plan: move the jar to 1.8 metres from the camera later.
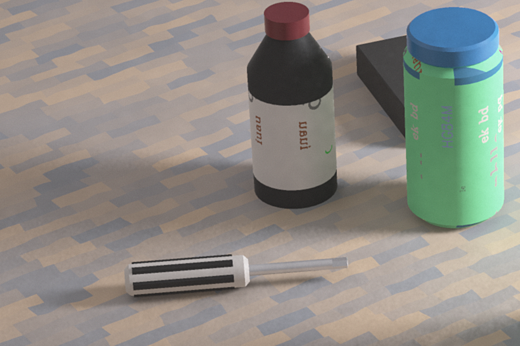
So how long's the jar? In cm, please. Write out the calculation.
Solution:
Distance ≈ 171.6 cm
Edges: (452, 7), (454, 228)
Apparent size = sqrt((454 - 452)^2 + (228 - 7)^2) = 221 px
Focal length ≈ 2600 px
Physical size = distance * apparent size / focal length = 171.6 * 221 / 2600 = 14.6 cm
